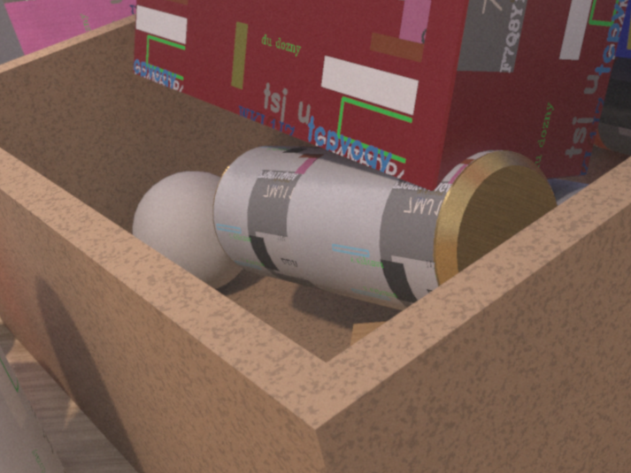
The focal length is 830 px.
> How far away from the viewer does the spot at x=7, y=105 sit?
380 mm
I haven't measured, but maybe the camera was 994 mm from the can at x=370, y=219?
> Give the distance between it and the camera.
250 mm
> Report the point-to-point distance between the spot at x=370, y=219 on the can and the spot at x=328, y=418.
114 mm
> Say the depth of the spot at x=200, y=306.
182 mm
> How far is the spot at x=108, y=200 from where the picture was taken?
424 mm
